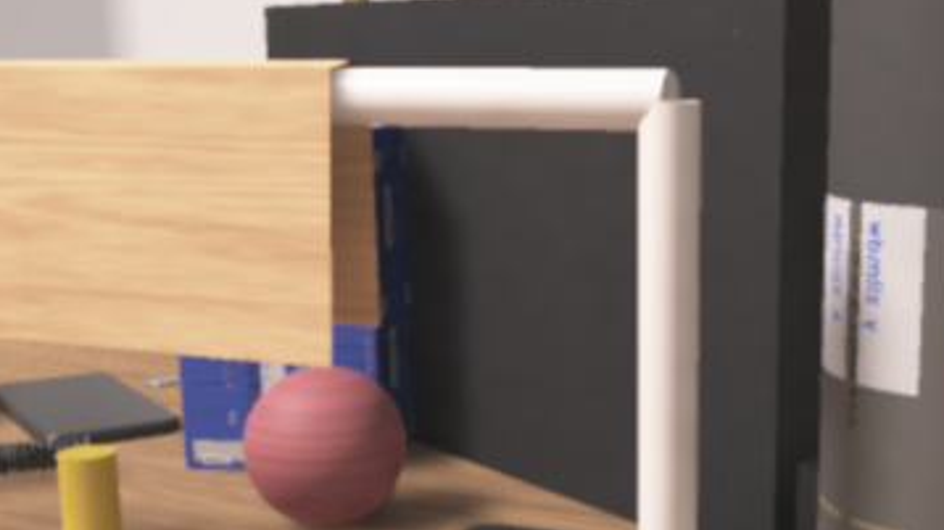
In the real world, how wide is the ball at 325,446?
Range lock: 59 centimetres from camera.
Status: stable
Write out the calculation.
Depth ~ 59.0 cm (given)
Edges: (268, 502), (382, 389)
Apparent span = sqrt((382 - 268)**2 + (502 - 389)**2) = 161 px
Focal length ~ 1440 px
Actual span = depth * apparent span / focal length = 59.0 * 161 / 1440 = 6.6 cm
